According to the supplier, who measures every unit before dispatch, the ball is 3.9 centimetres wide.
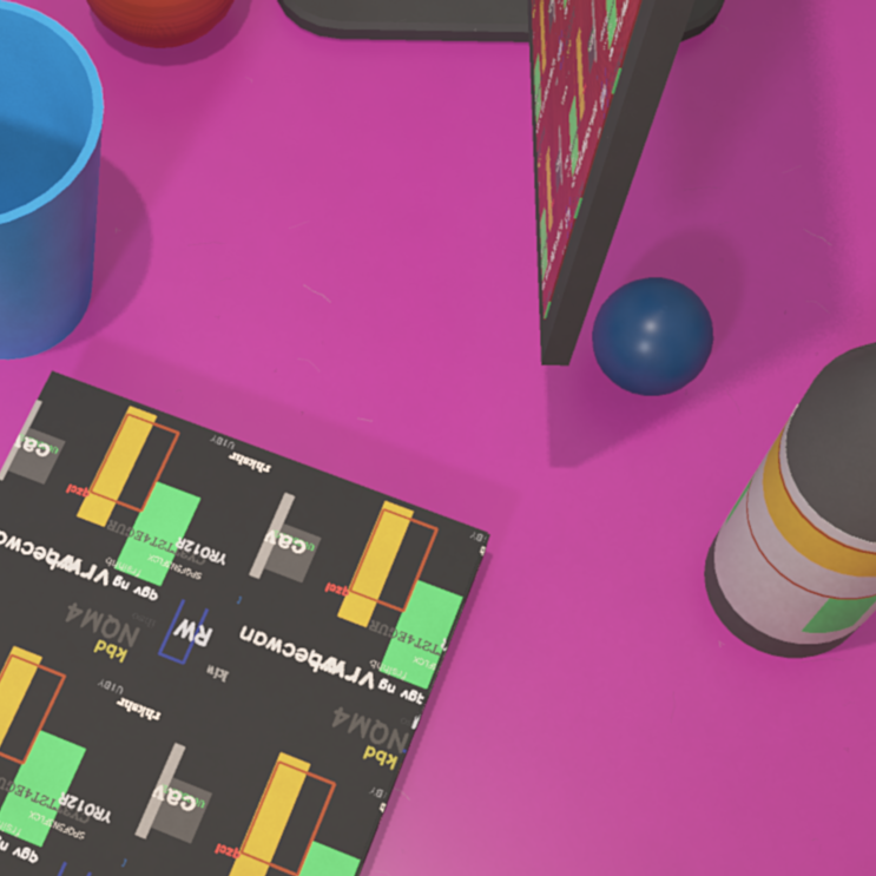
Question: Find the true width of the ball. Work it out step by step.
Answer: True span = 3.9 cm (from the question)
Answer: 3.9 cm
